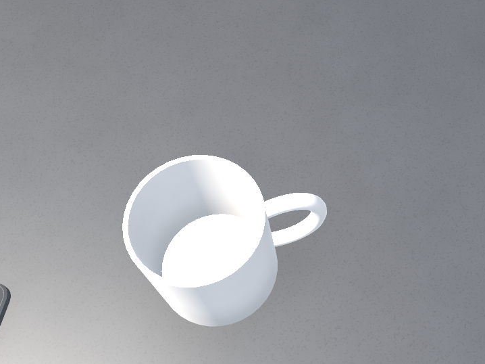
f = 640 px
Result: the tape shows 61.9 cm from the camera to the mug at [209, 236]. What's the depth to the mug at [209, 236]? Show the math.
Distance from the camera = 61.9 cm (from the question)
No estimate is needed, so the answer is 61.9 cm.
